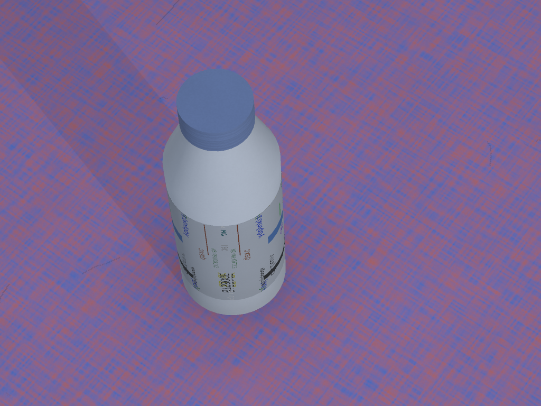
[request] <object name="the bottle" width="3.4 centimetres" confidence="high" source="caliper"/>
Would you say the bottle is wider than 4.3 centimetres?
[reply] No
